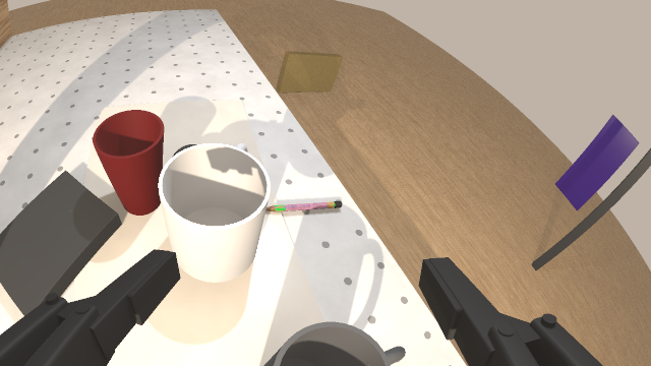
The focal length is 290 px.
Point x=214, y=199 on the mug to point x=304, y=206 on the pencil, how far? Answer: Approx. 10.3 centimeters
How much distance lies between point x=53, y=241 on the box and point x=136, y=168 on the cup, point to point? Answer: Approx. 12.1 centimeters
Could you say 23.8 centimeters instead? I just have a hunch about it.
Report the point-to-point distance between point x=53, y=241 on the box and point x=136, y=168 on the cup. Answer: Approx. 12.1 centimeters
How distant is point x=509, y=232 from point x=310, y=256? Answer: Approx. 166.7 centimeters
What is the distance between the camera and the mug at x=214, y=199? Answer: Approx. 29.1 centimeters
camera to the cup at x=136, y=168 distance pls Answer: Approx. 21.3 centimeters
